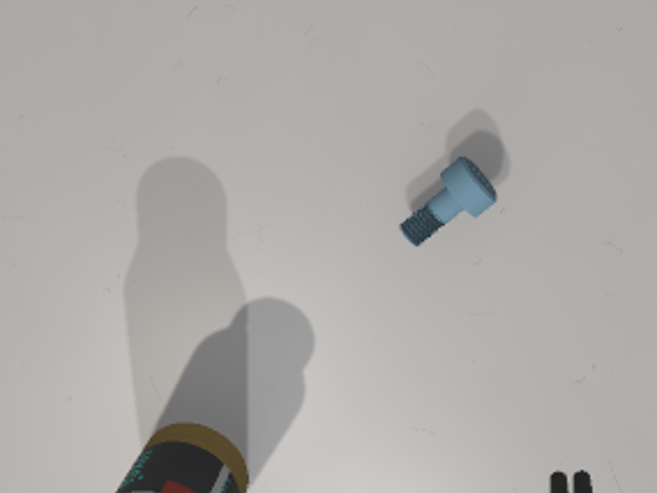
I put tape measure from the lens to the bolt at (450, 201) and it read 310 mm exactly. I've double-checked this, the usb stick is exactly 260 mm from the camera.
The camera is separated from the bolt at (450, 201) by 310 mm.
